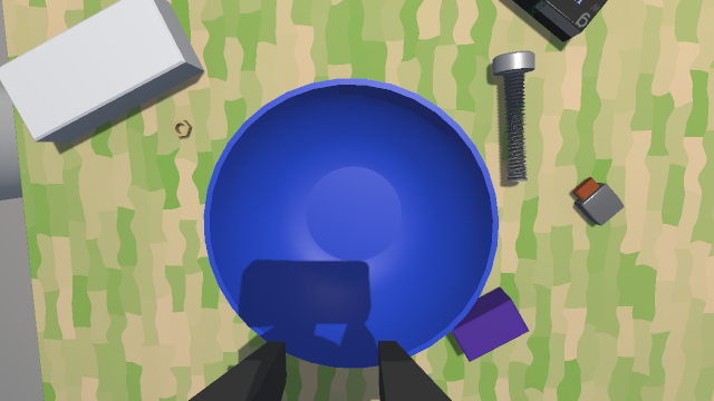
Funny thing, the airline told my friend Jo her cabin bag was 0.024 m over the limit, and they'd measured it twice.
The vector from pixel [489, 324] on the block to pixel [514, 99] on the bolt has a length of 0.133 m.
